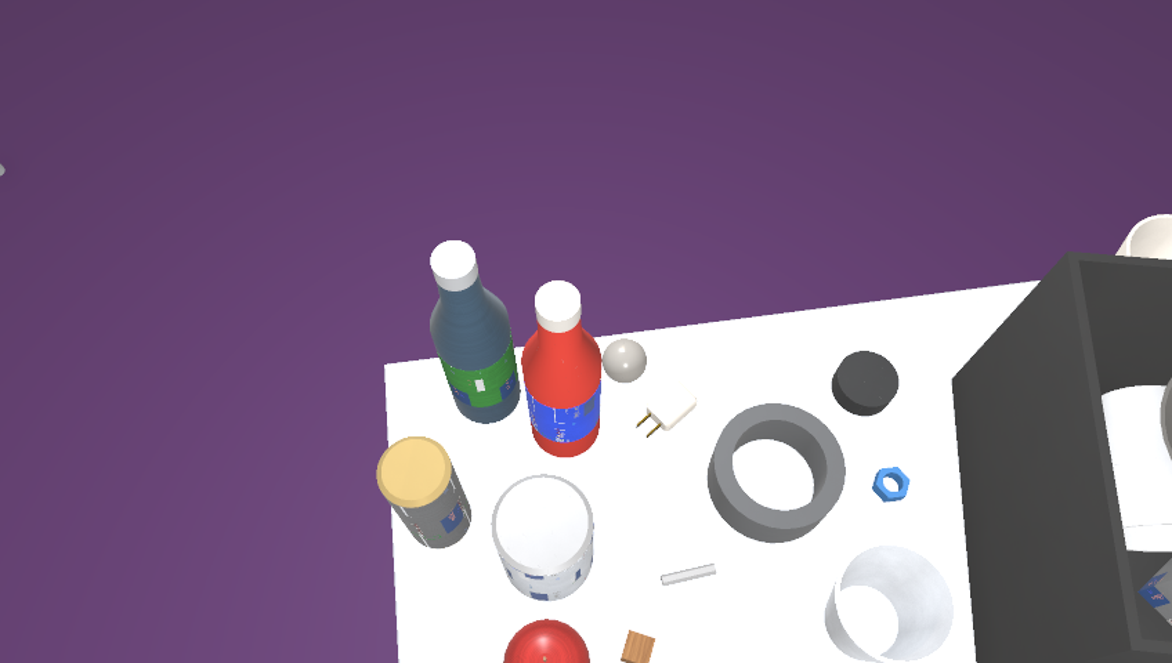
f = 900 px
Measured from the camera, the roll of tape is 0.765 meters away.
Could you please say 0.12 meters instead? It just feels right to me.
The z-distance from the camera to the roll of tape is 0.765 meters.
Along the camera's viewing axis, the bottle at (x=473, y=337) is 0.659 meters out.
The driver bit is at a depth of 0.73 meters.
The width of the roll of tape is 0.104 meters.
